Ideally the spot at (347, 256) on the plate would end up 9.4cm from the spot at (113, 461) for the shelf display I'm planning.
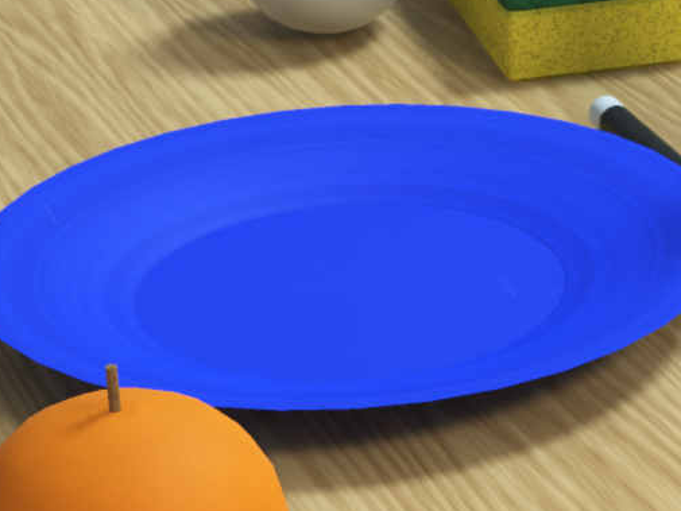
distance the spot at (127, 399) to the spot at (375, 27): 42.4cm
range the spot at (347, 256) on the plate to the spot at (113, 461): 24.2cm
